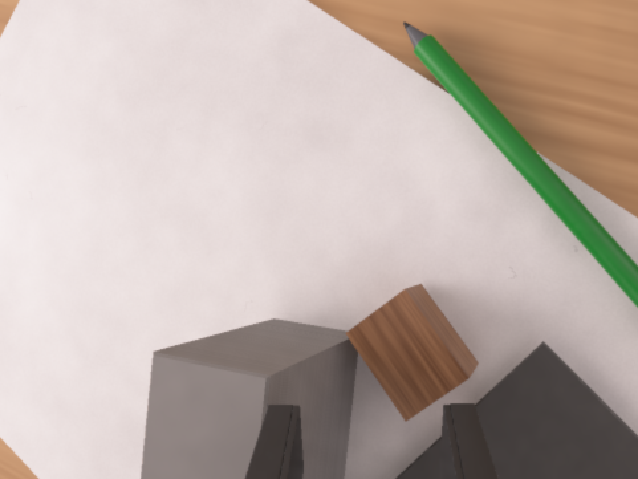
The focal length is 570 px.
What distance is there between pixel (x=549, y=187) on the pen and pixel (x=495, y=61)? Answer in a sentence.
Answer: It's about 5.1 centimetres.
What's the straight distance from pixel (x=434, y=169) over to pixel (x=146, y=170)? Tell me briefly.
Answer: Roughly 12.6 centimetres in a straight line.
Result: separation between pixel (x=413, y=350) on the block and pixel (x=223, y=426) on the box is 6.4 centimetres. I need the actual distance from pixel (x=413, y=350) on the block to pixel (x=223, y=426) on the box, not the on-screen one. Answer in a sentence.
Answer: It comes to 6.4 centimetres.
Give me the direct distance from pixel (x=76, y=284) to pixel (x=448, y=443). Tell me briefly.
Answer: 20.1 centimetres
